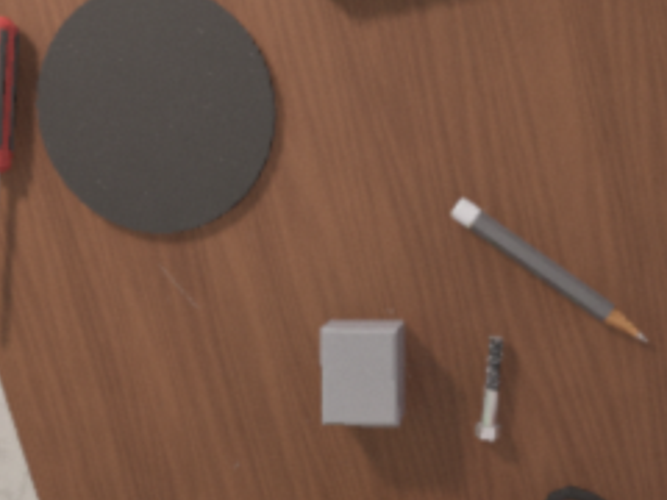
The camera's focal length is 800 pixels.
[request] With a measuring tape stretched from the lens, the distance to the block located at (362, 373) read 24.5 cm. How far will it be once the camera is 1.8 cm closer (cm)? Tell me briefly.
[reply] That would be 22.7 cm.
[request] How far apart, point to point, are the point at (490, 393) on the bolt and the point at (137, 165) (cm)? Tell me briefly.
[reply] Straight line: 13.6 cm.
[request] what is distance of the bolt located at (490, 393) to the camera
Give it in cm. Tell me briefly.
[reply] It's 25 cm away.
